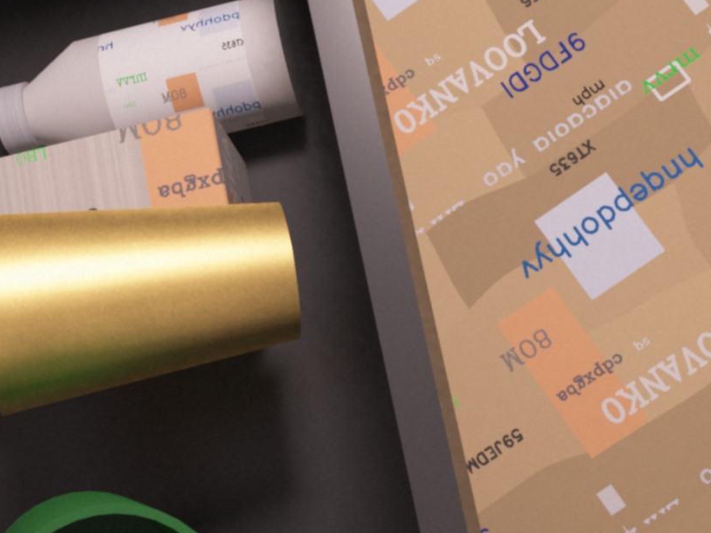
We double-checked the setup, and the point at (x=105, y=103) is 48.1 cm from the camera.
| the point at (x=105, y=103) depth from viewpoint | 48.1 cm. |
